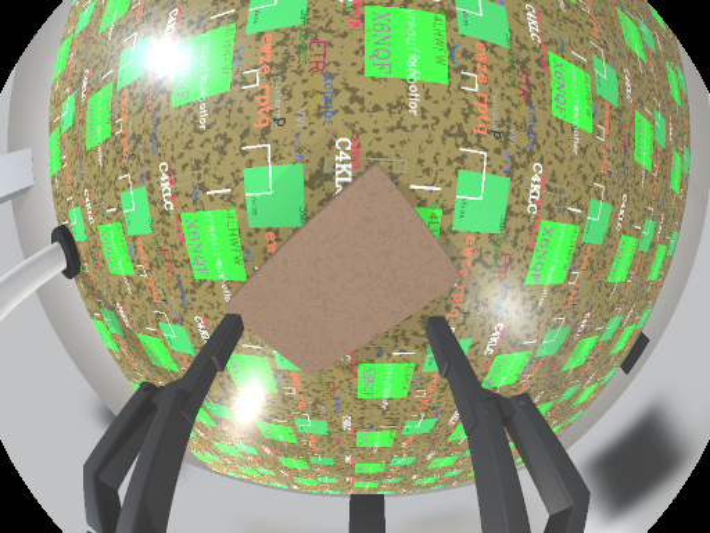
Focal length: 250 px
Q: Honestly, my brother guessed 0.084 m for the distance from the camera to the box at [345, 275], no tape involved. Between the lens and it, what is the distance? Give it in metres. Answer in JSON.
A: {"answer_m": 0.173}
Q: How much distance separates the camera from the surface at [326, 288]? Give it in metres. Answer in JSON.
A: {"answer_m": 0.177}
